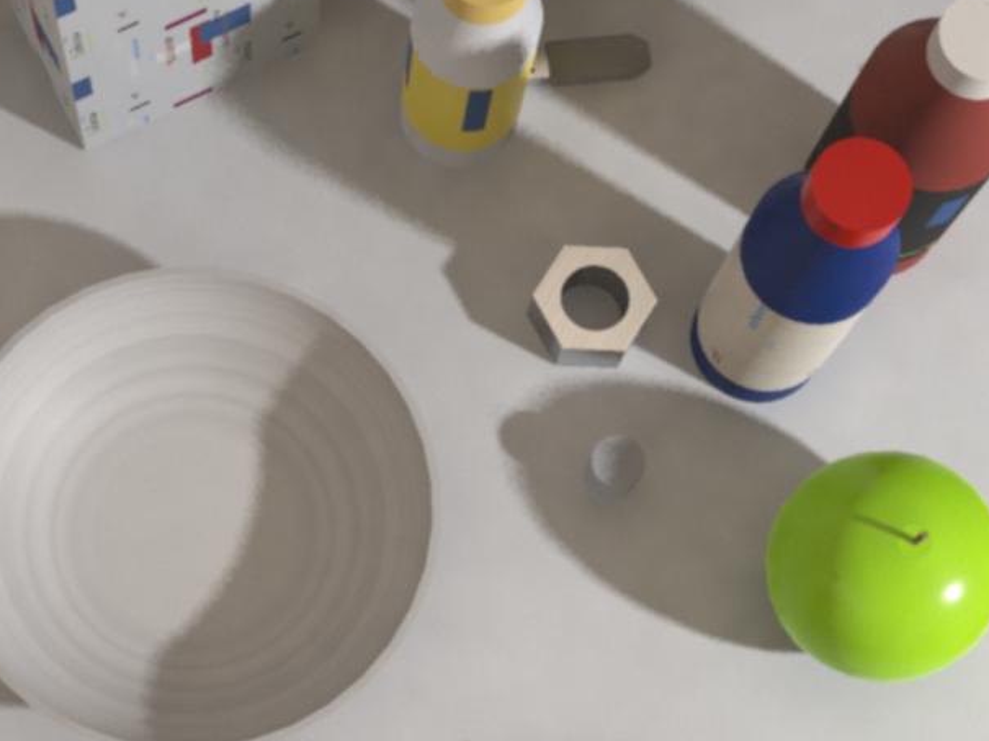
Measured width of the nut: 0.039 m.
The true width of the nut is 0.039 m.
